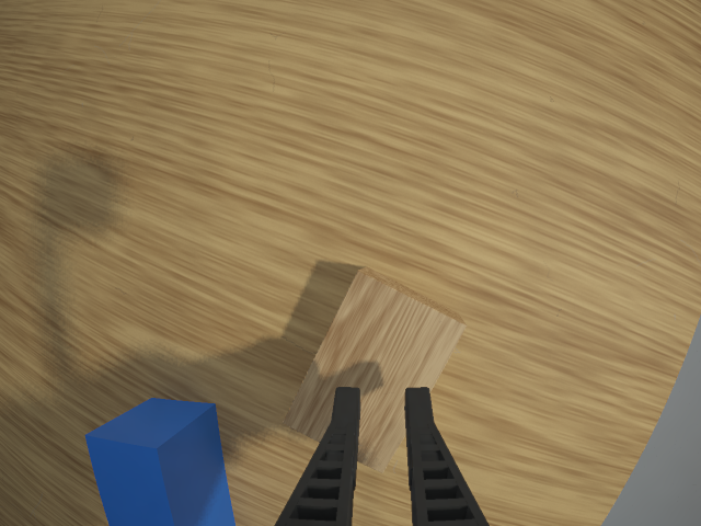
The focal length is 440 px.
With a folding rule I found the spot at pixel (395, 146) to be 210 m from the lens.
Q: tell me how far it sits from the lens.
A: About 213 millimetres, going by the photo. Is 210 m a typo?
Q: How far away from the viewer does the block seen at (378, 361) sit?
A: ~179 millimetres
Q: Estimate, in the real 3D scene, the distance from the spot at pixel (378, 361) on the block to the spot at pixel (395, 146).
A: ~105 millimetres
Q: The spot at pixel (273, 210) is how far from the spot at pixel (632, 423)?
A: ~230 millimetres
